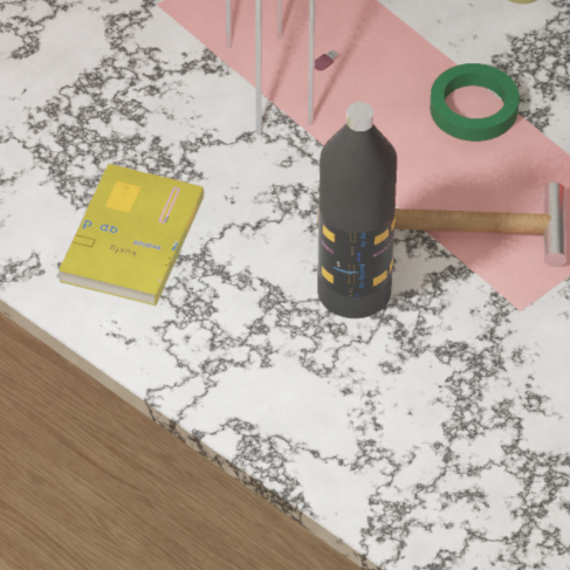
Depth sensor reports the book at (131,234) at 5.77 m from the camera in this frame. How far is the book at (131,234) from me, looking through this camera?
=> 5.77 m
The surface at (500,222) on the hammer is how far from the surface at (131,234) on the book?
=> approx. 0.59 m
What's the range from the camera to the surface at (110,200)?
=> approx. 5.82 m
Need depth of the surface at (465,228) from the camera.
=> approx. 5.8 m
